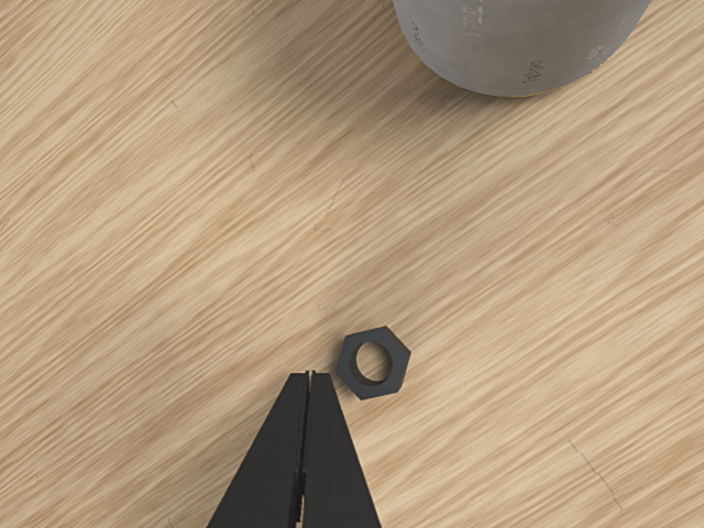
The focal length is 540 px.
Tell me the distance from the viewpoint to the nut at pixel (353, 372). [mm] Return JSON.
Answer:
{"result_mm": 160}
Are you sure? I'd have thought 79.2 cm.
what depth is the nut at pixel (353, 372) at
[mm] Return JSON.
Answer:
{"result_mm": 160}
